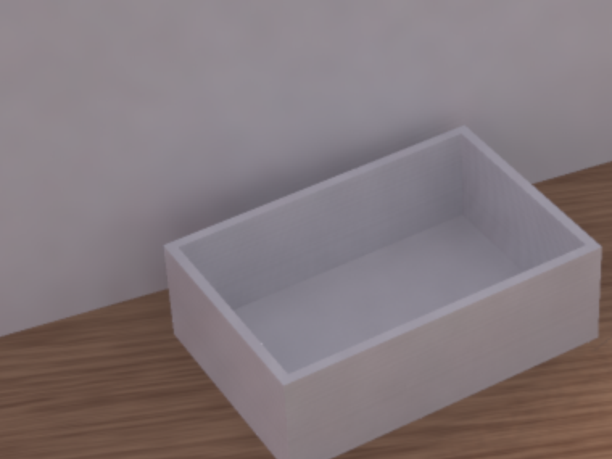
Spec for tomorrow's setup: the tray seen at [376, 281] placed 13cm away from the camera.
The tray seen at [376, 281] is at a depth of 71.6cm.
